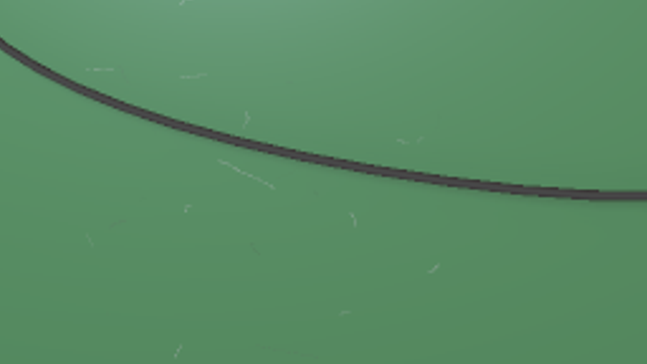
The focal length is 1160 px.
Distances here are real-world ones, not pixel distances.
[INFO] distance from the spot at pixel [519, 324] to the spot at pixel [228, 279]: 10.7 centimetres.
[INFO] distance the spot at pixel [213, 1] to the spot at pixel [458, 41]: 8.5 centimetres.
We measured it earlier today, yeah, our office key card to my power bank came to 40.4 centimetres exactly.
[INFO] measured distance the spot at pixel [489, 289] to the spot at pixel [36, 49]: 18.6 centimetres.
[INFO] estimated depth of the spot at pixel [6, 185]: 44.6 centimetres.
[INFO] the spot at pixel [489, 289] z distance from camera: 43.1 centimetres.
